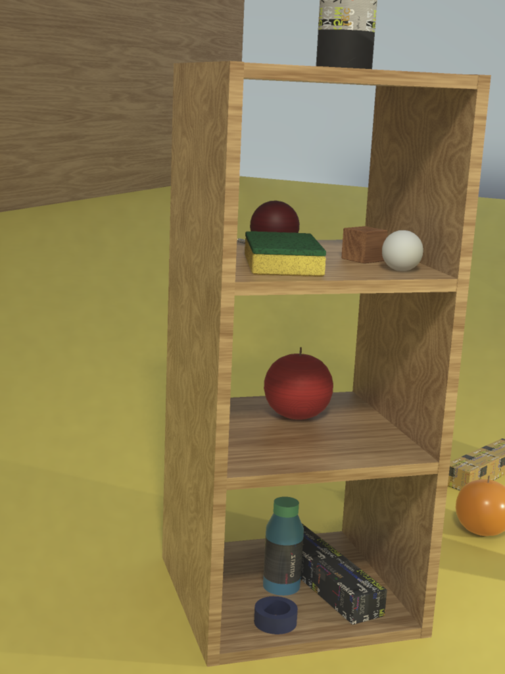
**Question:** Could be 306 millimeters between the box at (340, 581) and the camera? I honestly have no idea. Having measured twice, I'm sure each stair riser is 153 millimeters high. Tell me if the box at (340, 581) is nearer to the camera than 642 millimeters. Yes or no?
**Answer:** No

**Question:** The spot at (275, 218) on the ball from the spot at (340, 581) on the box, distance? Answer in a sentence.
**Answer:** As the crow flies, the spot at (275, 218) on the ball to the spot at (340, 581) on the box is 424 millimeters.

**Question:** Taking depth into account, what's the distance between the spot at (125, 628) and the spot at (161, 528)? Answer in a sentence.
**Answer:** From the spot at (125, 628) to the spot at (161, 528) it is 252 millimeters.

